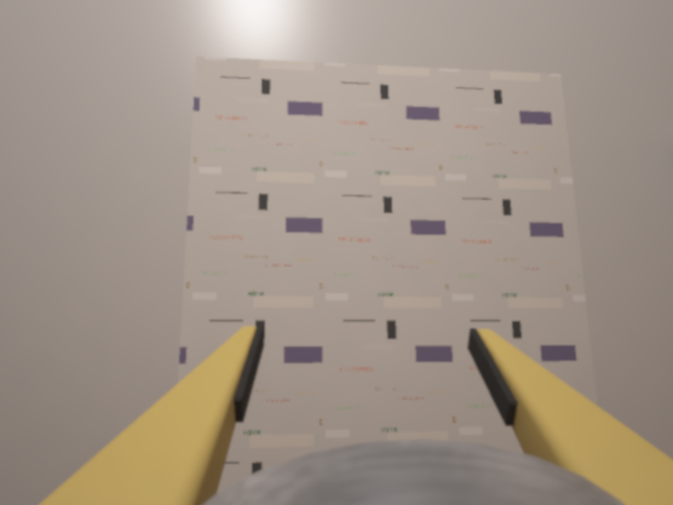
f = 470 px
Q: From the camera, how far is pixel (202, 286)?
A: Its depth is about 231 millimetres.
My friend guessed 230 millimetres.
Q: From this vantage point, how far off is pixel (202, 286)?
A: Depth: 231 millimetres.
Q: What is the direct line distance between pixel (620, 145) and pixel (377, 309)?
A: The distance is about 173 millimetres.
